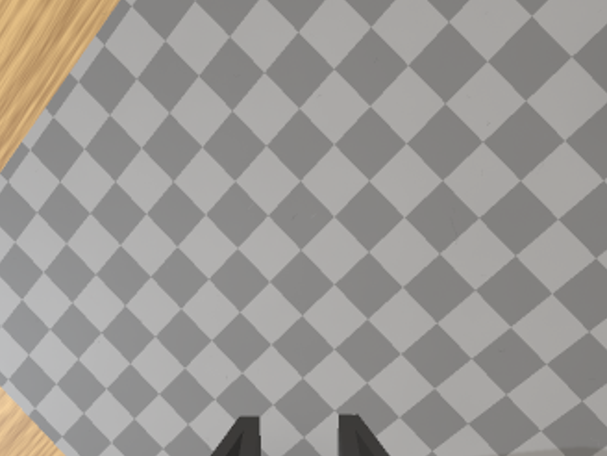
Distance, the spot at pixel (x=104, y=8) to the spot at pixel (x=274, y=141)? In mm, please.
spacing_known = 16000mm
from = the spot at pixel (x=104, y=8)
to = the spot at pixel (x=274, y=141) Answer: About 113mm, going by the photo. Is 16000mm a typo?
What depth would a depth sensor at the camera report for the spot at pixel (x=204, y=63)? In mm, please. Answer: Approximately 294mm
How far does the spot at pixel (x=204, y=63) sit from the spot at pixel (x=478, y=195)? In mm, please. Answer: Approximately 151mm
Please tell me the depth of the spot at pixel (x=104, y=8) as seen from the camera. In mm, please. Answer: Approximately 305mm
